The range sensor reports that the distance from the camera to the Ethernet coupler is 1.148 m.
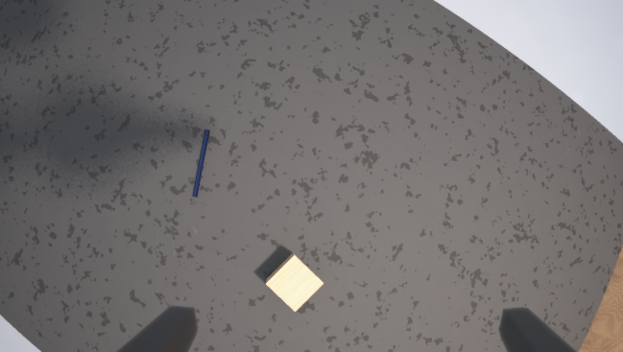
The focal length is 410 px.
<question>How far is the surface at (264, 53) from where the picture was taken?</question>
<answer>About 0.408 m</answer>
